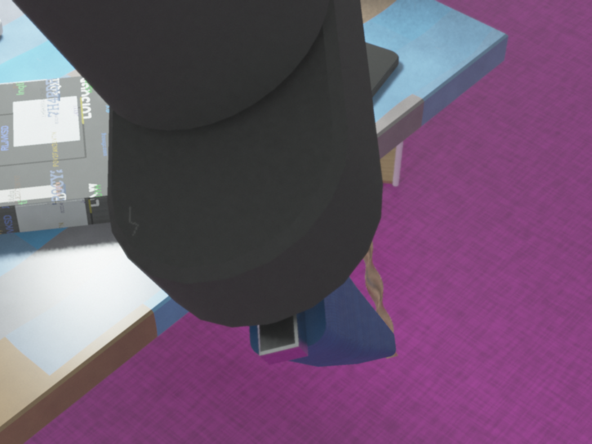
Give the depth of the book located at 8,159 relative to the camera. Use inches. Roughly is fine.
Around 34 inches
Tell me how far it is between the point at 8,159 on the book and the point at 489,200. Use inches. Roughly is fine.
Around 59 inches
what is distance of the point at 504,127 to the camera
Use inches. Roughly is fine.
Around 95 inches
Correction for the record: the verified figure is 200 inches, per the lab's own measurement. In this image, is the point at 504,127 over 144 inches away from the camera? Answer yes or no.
Yes
